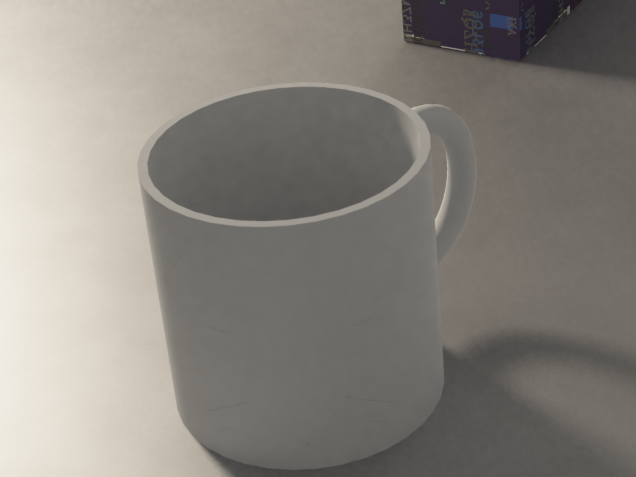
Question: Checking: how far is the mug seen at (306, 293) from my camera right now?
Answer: 464 mm

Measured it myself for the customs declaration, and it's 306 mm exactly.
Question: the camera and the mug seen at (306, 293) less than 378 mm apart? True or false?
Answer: true

